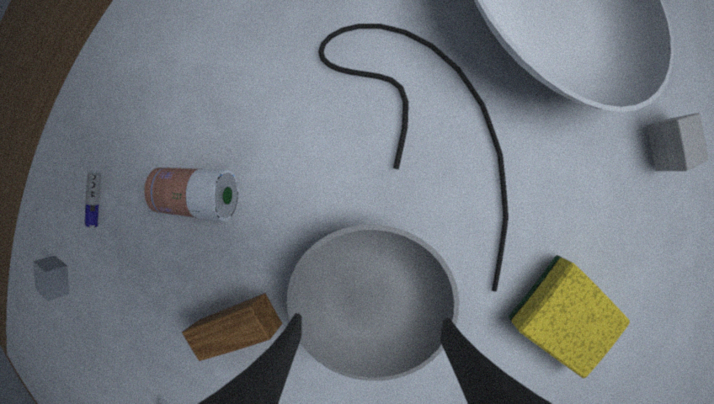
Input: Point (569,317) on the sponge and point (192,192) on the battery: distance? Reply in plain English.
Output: The 3D distance between point (569,317) on the sponge and point (192,192) on the battery comes to 0.256 m.
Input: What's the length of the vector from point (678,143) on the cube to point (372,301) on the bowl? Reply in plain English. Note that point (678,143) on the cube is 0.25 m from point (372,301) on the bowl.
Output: Between point (678,143) on the cube and point (372,301) on the bowl, the distance is 0.25 m.
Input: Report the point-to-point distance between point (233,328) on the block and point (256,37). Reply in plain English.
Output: In the real scene, point (233,328) on the block and point (256,37) are separated by 0.204 m, point to point.
